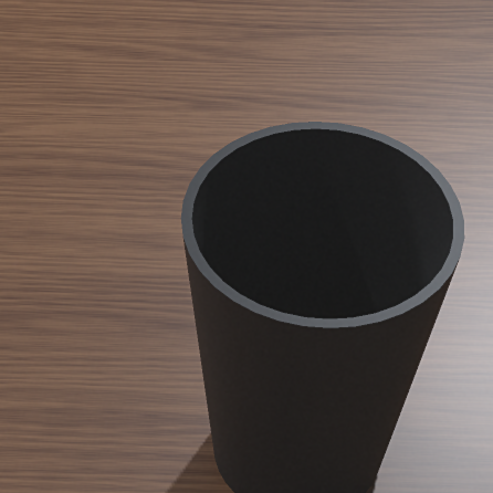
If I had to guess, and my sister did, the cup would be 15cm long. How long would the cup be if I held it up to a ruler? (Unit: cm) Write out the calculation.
Distance from the camera ≈ 50.3 cm
Endpoints: (225, 481), (360, 127)
Span in pixels = √((360 - 225)² + (481 - 127)²) = 379 px
Focal length ≈ 1680 px
True span = distance from the camera × span in pixels / focal length = 50.3 × 379 / 1680 = 11.3 cm
